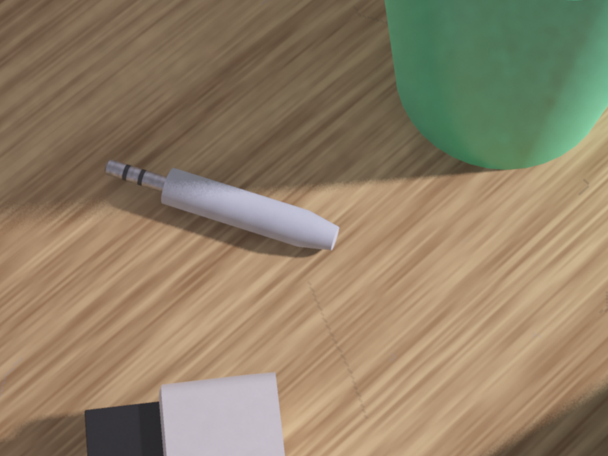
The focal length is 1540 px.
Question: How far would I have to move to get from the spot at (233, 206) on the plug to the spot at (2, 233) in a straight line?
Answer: around 5 cm

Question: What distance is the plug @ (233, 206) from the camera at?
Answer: around 32 cm

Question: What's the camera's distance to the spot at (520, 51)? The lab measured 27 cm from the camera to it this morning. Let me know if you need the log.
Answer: 27 cm

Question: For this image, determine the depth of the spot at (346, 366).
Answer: around 31.9 cm

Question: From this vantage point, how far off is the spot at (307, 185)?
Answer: around 33.4 cm

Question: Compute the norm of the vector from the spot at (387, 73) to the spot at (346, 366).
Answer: around 6.9 cm

